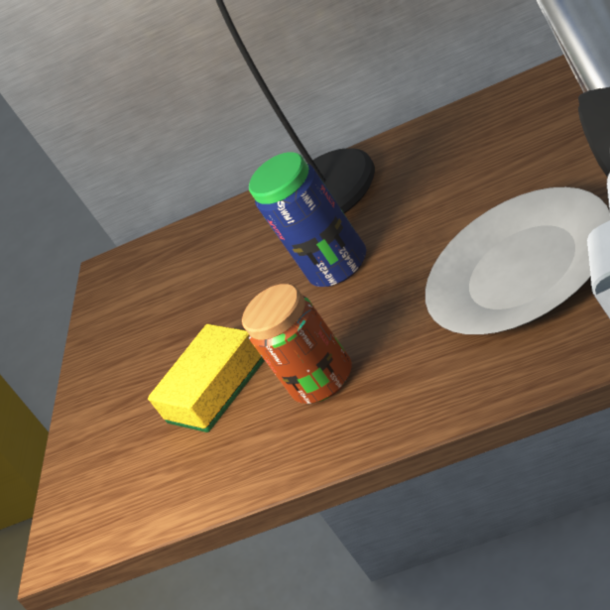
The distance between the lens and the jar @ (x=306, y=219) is 2.26 m.
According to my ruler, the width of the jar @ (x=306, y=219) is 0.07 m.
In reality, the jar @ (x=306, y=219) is 0.07 m wide.
